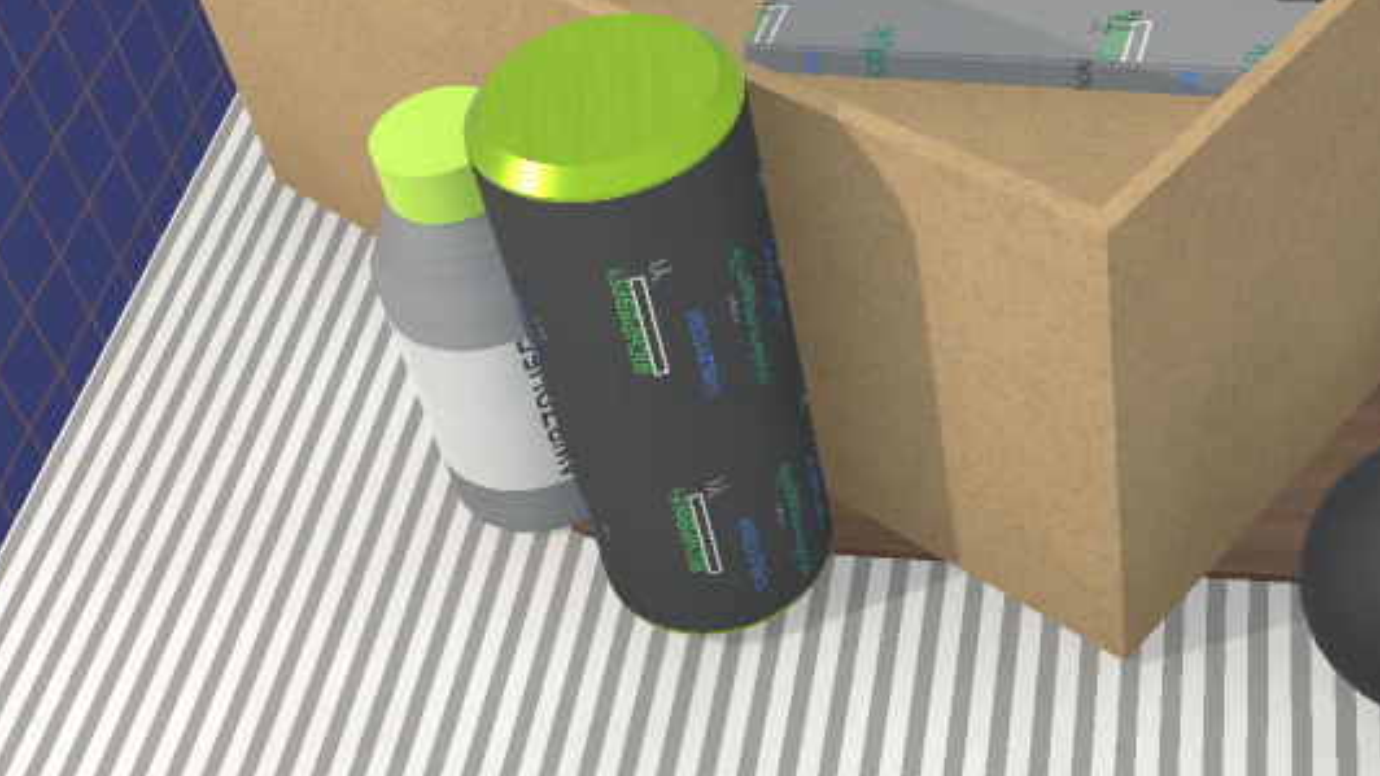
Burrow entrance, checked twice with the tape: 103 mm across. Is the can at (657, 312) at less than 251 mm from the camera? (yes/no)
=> no
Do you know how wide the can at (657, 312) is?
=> 51 mm
